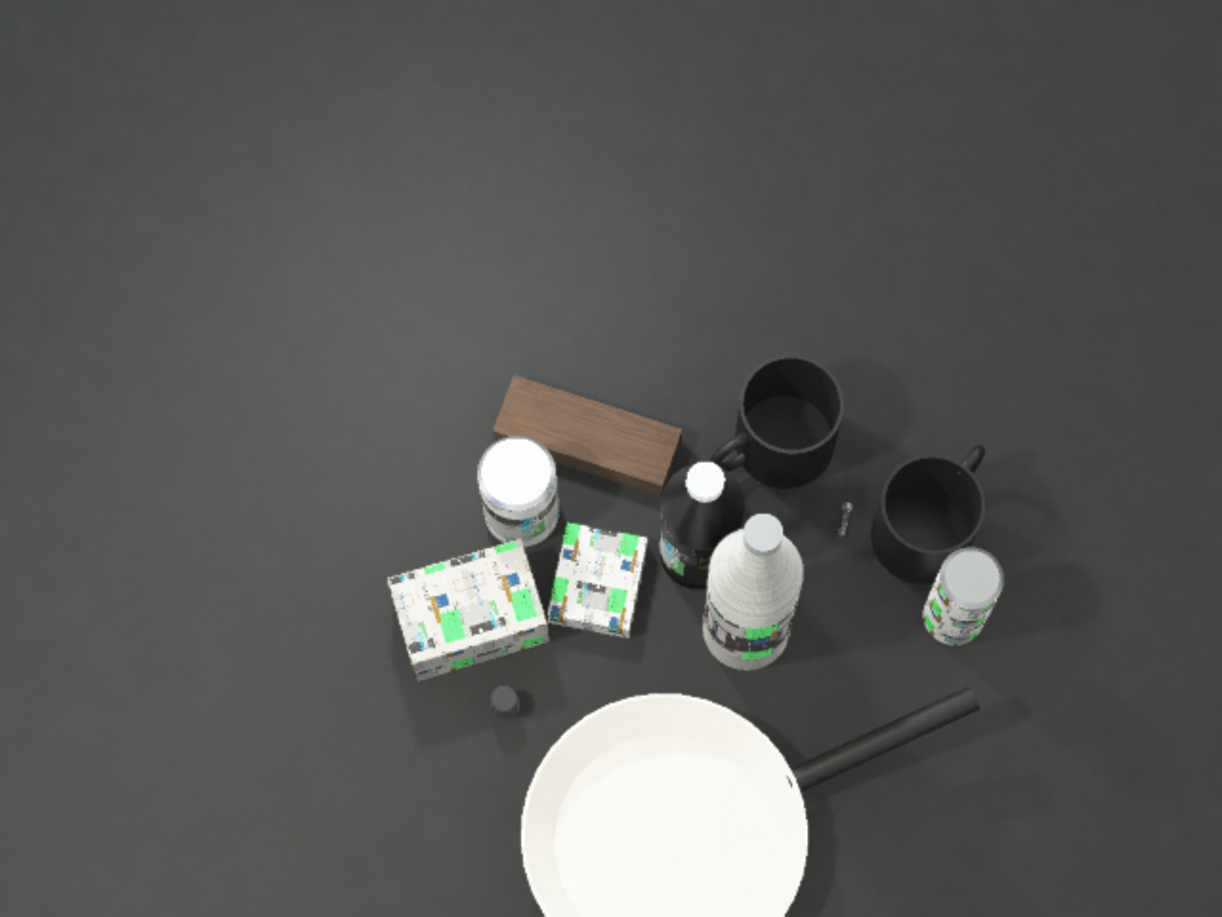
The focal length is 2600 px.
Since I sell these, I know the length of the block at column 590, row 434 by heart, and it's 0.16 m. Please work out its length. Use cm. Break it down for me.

Actual size = 16.0 cm (as stated)
So the length is 16.0 cm.
